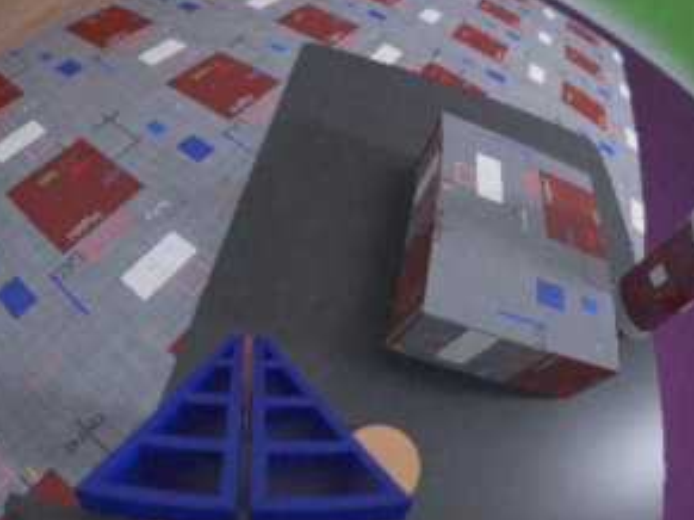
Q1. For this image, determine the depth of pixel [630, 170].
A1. About 48.8 centimetres

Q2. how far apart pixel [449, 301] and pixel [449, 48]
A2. About 41.5 centimetres

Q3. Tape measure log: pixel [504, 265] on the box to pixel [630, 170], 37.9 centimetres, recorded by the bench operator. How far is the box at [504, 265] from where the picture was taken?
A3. About 26 centimetres

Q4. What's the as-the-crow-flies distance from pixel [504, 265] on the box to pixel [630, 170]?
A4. 37.9 centimetres

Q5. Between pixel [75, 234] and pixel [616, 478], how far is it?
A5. About 43.4 centimetres

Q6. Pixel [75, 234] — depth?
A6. About 25 centimetres

